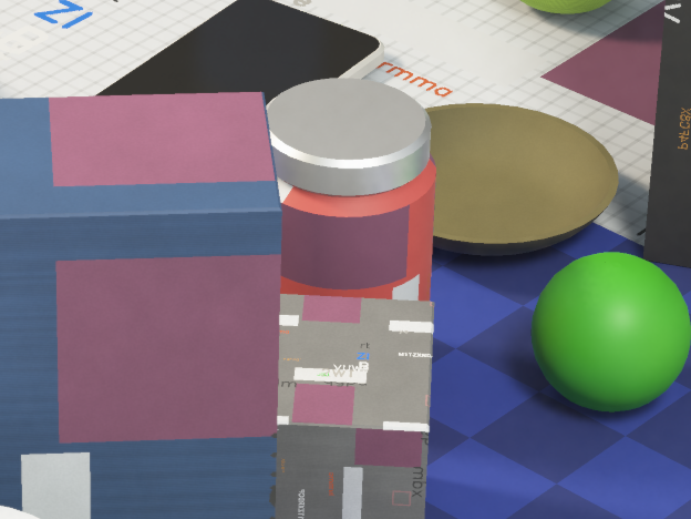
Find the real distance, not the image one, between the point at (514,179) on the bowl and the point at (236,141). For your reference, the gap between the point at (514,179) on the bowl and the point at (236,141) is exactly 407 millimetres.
I get 407 millimetres.
